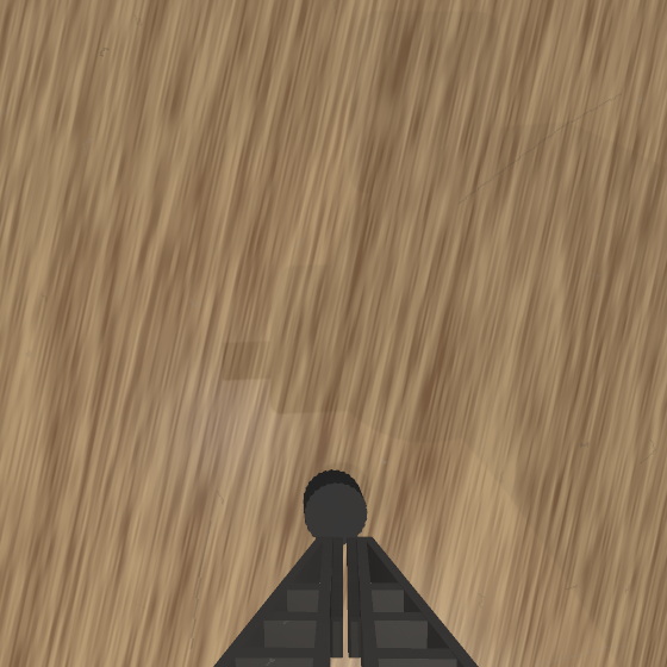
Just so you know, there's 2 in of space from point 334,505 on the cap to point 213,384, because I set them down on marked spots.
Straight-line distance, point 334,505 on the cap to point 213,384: 2 in.
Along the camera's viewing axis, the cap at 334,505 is 6 in out.
